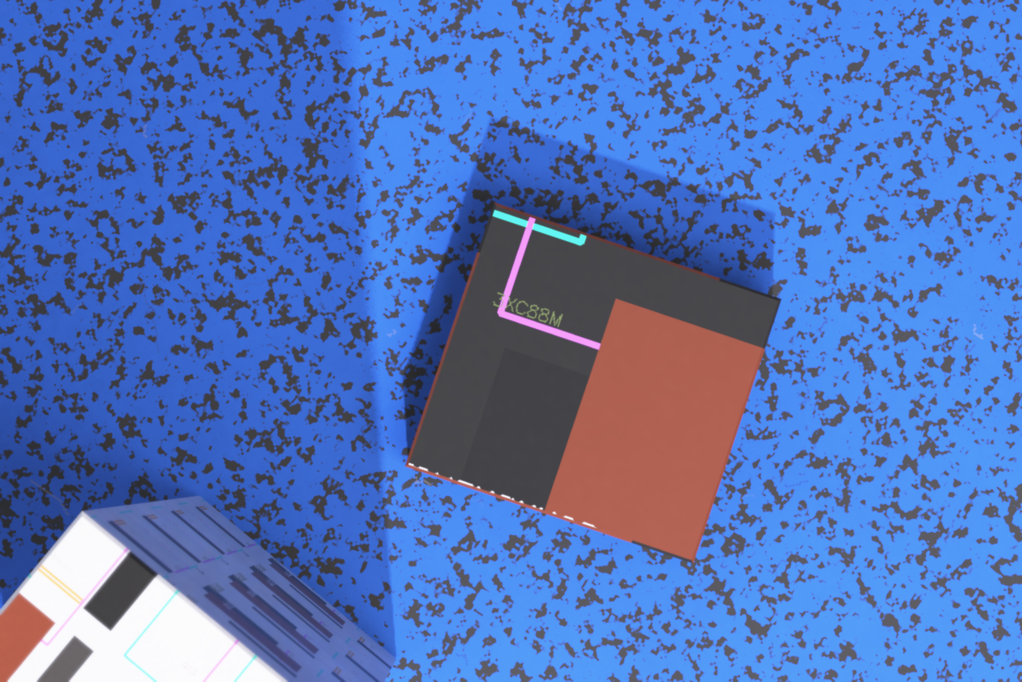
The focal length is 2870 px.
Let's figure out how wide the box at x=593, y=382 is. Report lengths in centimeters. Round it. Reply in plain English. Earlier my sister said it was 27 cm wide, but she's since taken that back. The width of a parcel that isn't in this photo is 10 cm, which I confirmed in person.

Just about 8 cm.

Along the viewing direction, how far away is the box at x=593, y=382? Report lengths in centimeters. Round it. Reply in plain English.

Approximately 76 cm.

